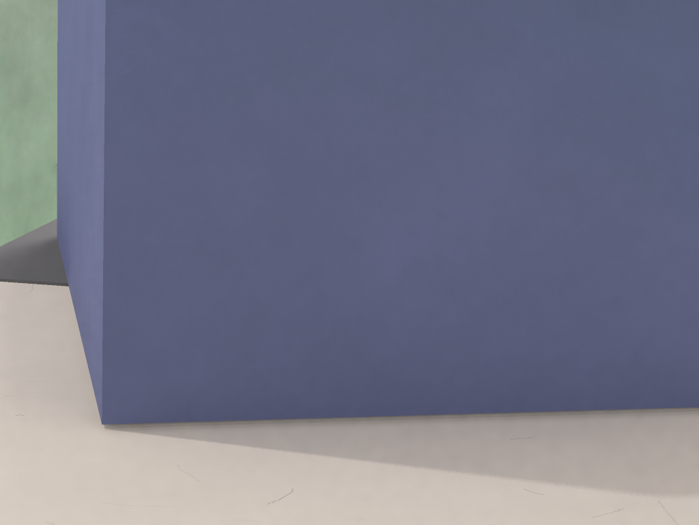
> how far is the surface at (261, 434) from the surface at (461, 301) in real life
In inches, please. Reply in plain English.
Roughly 3.6 in in a straight line.
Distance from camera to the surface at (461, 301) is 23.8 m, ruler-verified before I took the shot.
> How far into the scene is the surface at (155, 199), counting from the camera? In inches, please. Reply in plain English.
I'd say 22.4 in.
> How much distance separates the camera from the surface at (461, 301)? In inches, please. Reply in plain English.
I think there's been a mix-up: it looks like 23.8 in, not 23.8 m.
